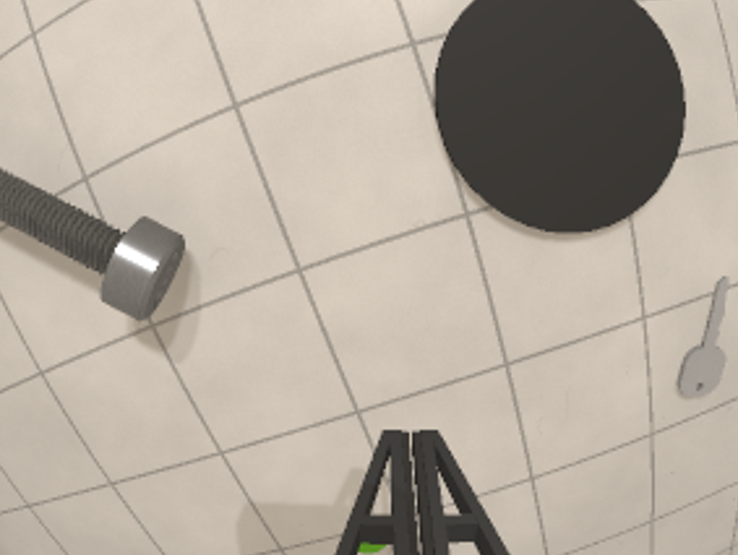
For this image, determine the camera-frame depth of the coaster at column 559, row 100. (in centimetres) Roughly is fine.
It's roughly 16 centimetres from the lens.
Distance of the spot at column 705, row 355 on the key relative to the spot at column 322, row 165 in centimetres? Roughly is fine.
The distance is about 17 centimetres.
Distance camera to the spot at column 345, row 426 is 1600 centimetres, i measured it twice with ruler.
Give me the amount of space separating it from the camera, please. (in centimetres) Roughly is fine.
Roughly 19 centimetres. The 1600 centimetres figure must have the wrong number or unit.
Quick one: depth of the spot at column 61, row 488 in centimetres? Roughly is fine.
It's 20 centimetres away.
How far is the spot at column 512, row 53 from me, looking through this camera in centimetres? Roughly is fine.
The spot at column 512, row 53 sits about 15 centimetres away.
